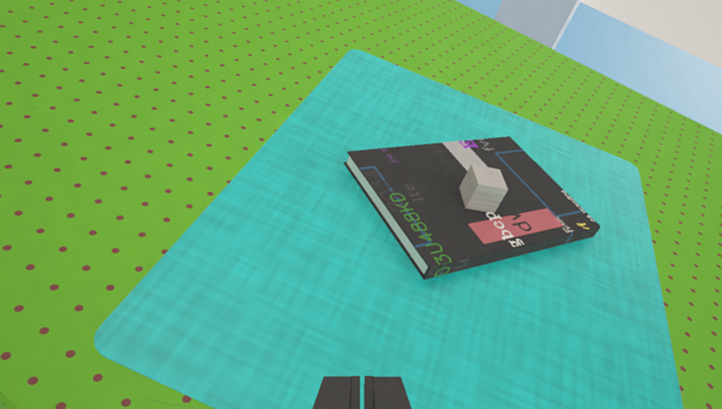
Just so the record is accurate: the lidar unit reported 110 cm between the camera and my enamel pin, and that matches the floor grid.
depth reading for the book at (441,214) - 38.4 cm
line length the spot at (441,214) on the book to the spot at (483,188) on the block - 3.5 cm
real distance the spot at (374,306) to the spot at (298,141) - 15.8 cm
